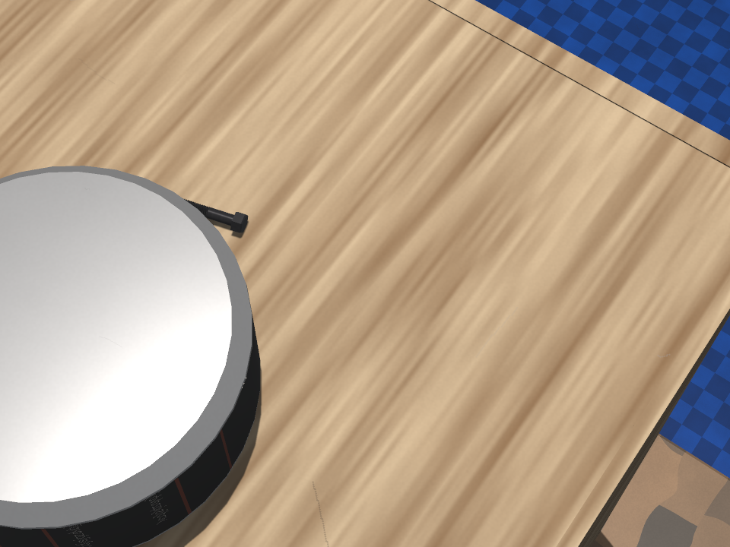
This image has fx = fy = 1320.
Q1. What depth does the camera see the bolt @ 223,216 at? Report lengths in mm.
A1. approximately 329 millimetres

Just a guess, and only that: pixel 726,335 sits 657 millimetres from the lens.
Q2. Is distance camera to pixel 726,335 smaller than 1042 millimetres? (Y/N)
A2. N

